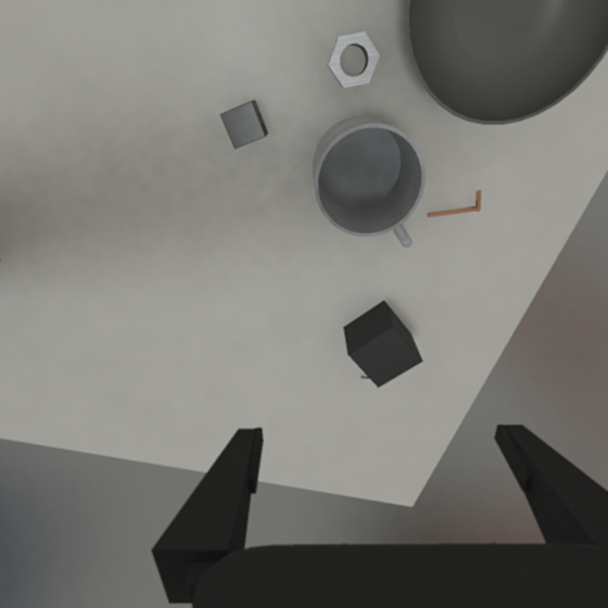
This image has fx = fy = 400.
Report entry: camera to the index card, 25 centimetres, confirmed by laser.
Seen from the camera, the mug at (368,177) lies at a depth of 41.1 centimetres.
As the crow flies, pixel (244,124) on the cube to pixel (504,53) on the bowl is 24 centimetres.
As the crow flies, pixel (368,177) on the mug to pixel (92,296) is 34.6 centimetres.
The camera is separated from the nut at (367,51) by 34.6 centimetres.
